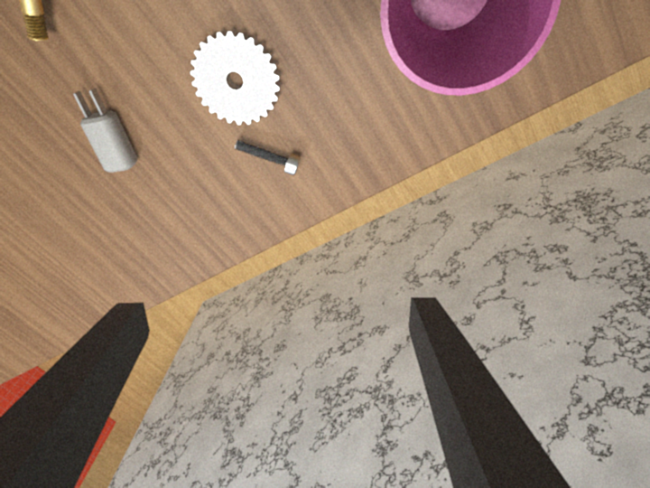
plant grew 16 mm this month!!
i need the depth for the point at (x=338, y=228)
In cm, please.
111.2 centimetres
